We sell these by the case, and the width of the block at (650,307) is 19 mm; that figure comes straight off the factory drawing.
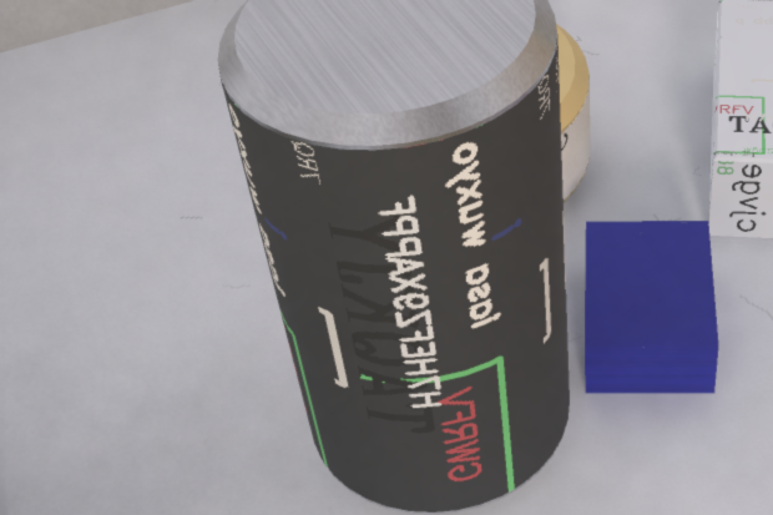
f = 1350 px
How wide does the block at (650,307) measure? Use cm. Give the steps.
Real size ~ 1.9 cm, as given
So the width is 1.9 cm.
